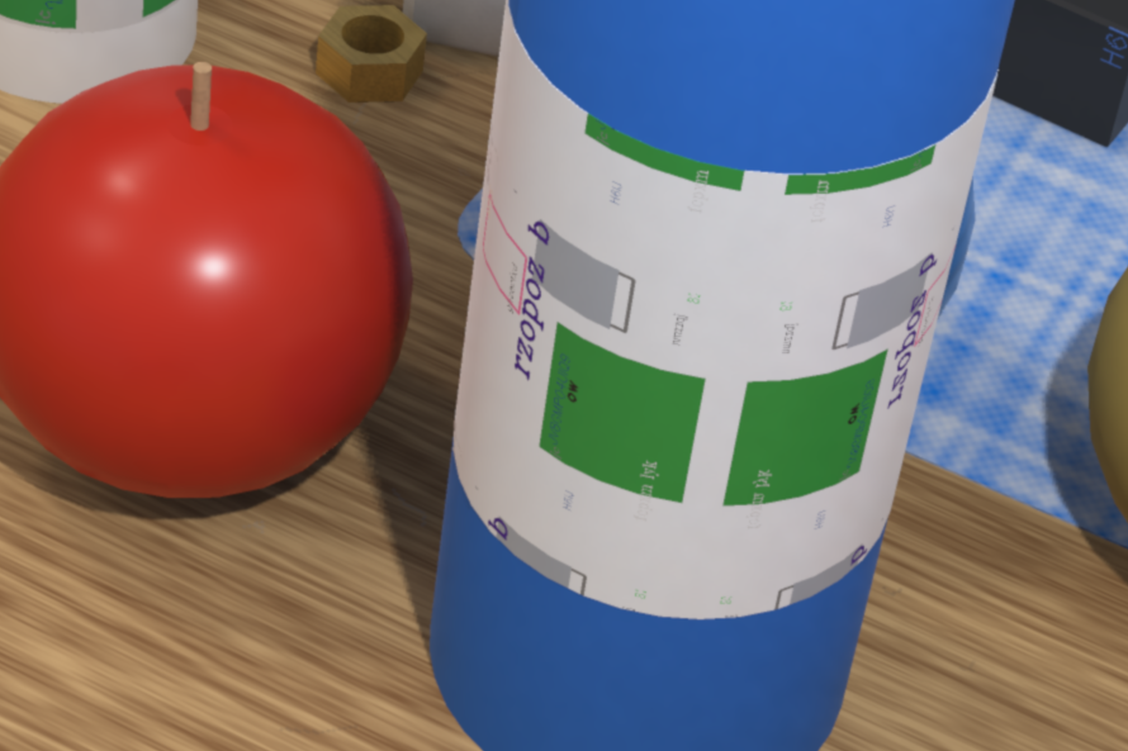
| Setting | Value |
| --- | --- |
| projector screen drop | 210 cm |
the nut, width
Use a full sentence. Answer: Edge to edge, the nut spans 1.8 cm.
